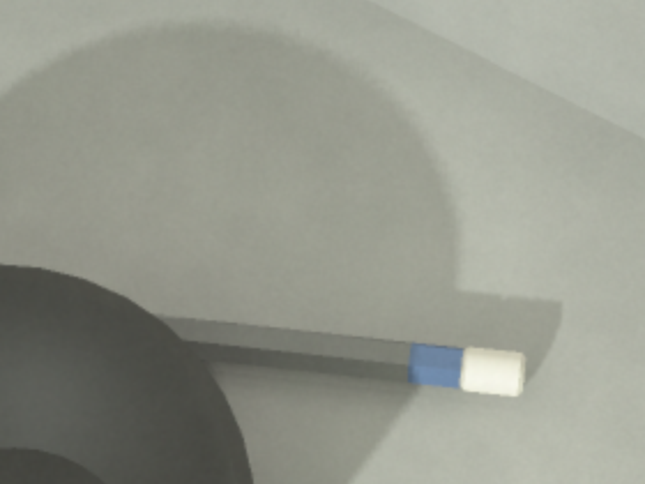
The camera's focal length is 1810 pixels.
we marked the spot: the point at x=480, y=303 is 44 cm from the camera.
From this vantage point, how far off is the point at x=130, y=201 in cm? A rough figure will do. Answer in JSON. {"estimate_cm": 46}
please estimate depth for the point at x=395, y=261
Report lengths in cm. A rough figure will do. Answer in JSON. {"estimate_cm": 45}
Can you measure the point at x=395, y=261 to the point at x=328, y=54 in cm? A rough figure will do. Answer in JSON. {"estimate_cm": 6}
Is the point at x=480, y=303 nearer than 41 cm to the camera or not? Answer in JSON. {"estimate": false}
